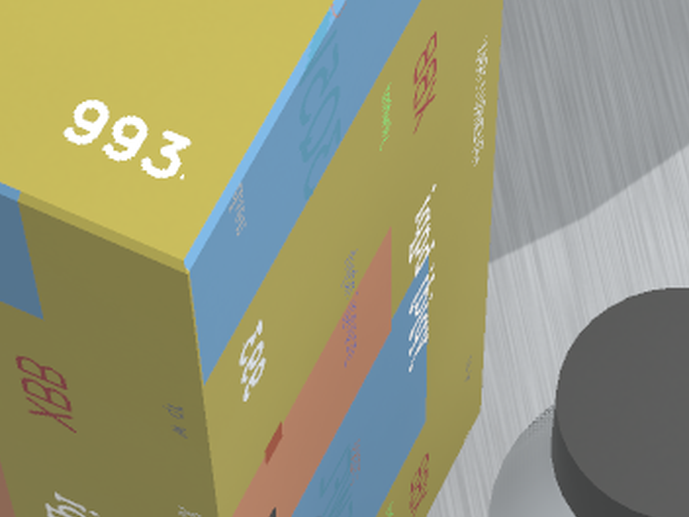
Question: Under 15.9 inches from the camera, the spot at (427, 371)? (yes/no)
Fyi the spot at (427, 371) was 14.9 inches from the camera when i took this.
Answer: yes

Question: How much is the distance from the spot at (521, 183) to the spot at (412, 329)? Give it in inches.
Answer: 3.4

